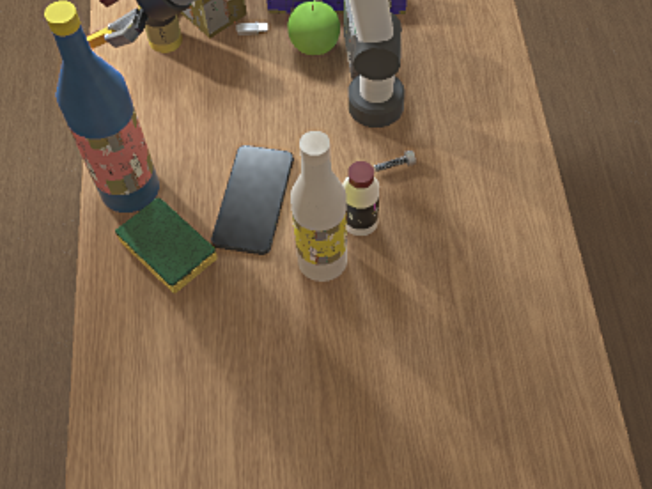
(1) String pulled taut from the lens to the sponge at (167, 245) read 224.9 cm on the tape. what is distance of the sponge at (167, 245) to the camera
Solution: 224.9 cm
